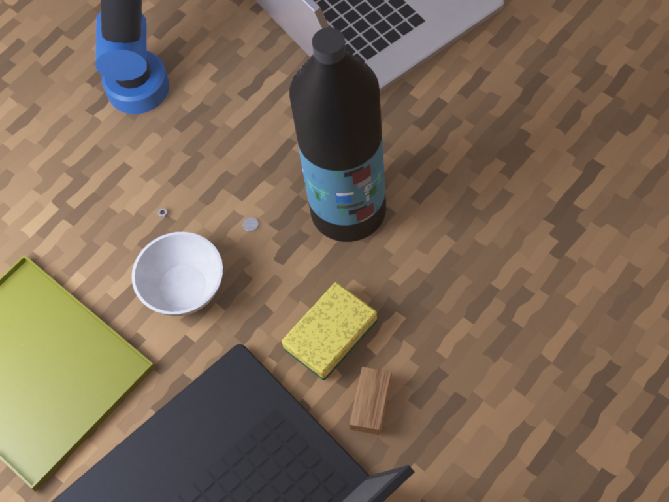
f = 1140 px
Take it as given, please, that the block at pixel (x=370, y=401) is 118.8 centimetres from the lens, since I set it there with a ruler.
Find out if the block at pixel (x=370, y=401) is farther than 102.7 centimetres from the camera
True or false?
true
